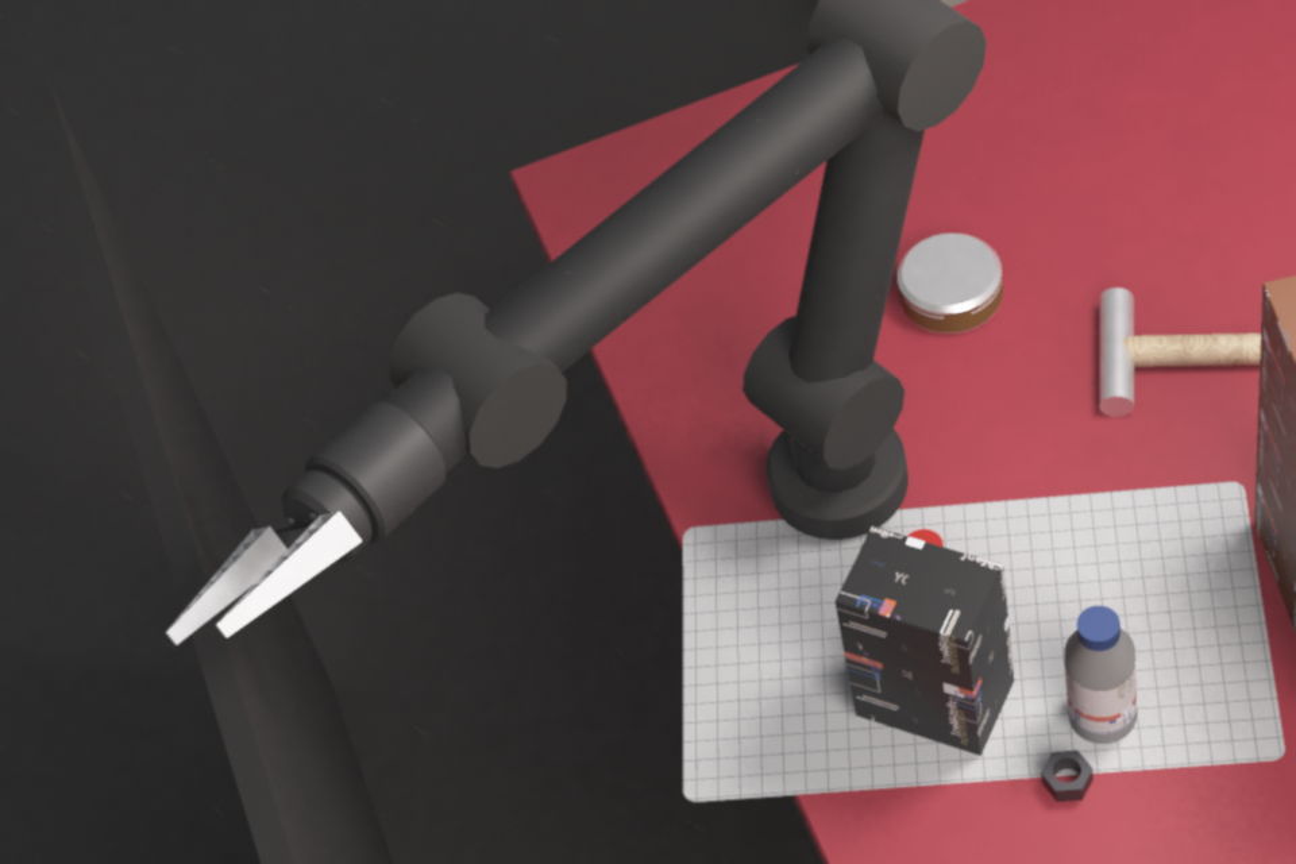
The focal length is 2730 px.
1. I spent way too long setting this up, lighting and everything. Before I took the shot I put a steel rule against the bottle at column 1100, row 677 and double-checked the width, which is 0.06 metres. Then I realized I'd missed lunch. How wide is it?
0.06 metres
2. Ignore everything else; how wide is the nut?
0.04 metres
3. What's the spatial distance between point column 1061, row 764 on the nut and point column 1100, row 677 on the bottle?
0.11 metres
